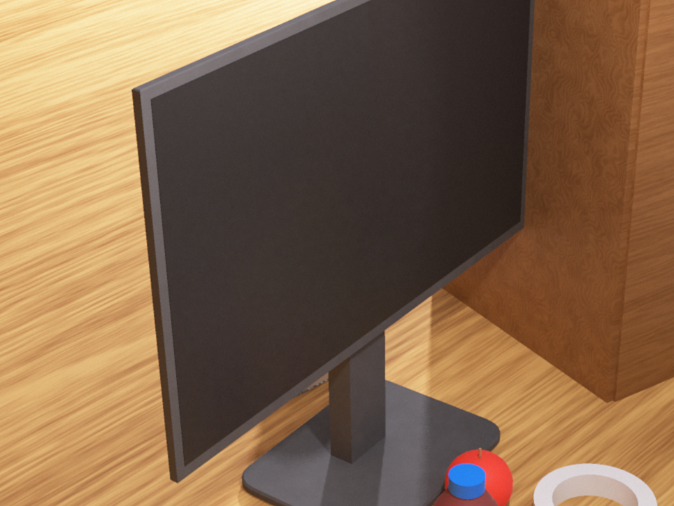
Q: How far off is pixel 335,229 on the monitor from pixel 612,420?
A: 39.7 centimetres
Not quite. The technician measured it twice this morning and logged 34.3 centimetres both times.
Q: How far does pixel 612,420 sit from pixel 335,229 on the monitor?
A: 34.3 centimetres
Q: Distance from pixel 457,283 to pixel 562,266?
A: 17.4 centimetres
